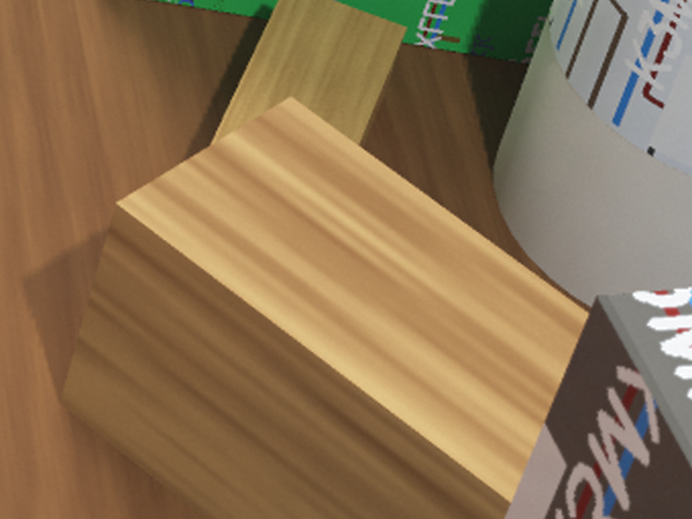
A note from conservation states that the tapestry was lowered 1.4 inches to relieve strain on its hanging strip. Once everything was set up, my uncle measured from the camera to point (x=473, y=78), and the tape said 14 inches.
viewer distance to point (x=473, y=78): 14 inches
